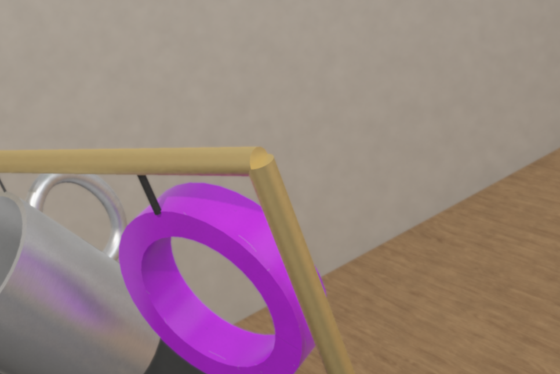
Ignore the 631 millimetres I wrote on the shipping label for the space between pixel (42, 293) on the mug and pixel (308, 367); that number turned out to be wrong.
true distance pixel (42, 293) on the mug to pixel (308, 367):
2023 millimetres
